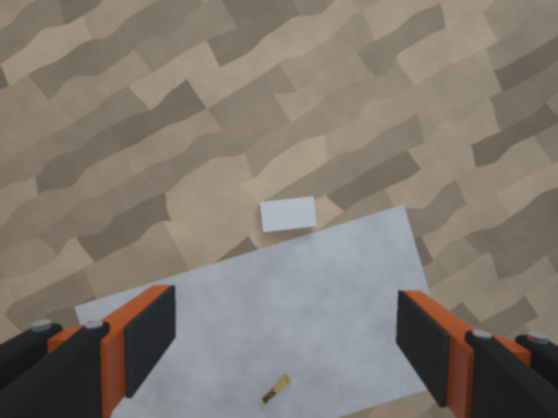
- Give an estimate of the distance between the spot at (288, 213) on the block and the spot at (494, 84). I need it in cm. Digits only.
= 28.6
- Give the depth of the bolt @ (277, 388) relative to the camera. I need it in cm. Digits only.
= 38.8
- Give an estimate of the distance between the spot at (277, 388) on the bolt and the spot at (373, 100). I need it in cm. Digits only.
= 35.5
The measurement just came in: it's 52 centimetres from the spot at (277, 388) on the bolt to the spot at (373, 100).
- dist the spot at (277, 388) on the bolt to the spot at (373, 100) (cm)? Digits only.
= 52
